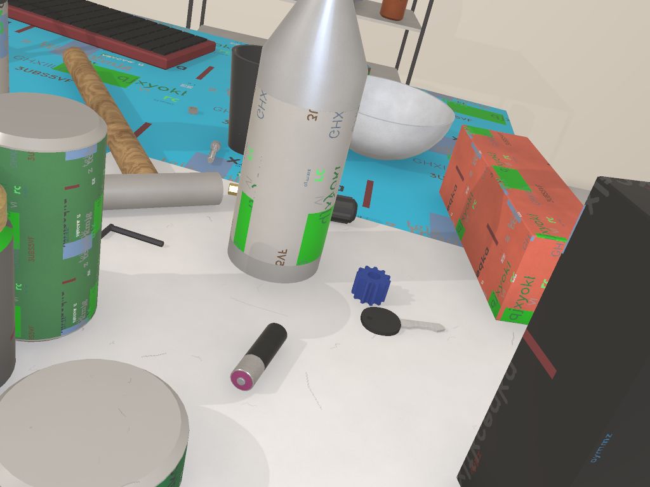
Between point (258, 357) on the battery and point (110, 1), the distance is 2749 mm.
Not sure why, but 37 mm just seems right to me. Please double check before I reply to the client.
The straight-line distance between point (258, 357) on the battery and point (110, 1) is 2749 mm.
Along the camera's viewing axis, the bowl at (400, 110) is 776 mm out.
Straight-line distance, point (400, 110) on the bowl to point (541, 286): 360 mm.
